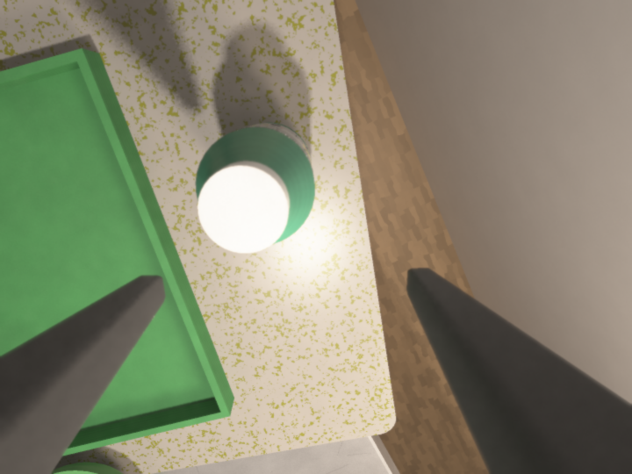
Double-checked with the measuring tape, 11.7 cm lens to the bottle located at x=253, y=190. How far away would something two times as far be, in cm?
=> 23.4 cm
